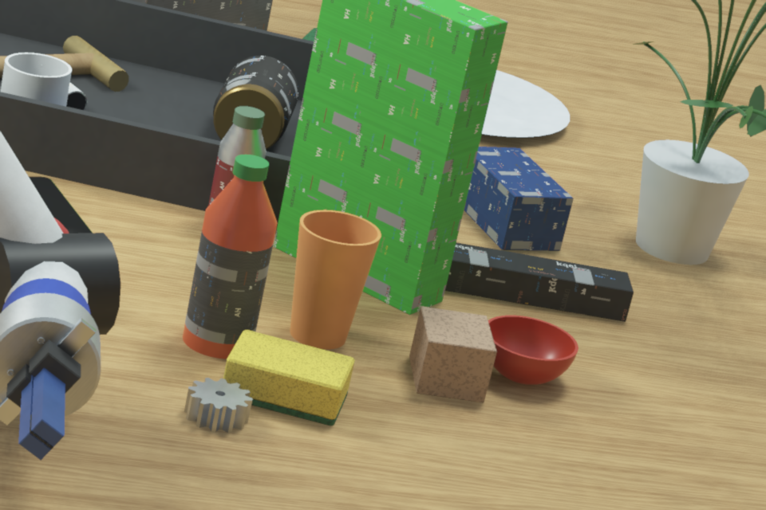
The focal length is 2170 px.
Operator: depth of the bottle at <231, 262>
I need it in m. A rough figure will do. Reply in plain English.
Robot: The bottle at <231, 262> sits about 1.9 m away.
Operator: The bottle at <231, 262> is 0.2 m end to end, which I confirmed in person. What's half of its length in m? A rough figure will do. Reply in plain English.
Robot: That would be 0.1 m.
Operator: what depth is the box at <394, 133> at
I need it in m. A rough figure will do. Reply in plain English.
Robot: 2.2 m.
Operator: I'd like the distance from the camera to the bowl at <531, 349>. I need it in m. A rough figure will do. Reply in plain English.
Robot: The depth is 2.2 m.
